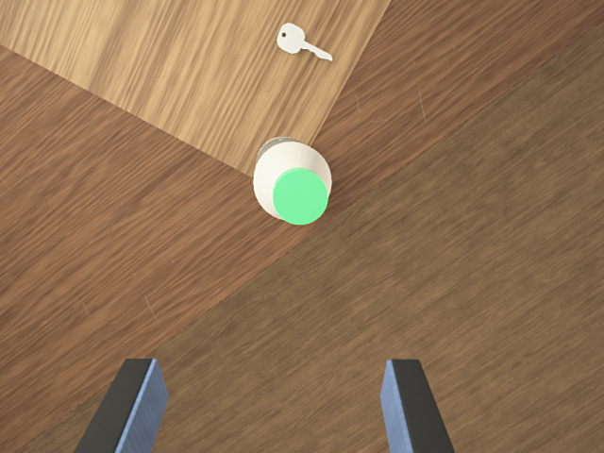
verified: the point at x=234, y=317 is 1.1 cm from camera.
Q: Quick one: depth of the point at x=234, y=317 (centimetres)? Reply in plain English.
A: It looks closer to 118.3 cm, so I'd double-check that 1.1 cm.
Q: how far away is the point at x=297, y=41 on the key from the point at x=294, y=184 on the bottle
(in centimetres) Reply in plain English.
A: roughly 19.3 cm
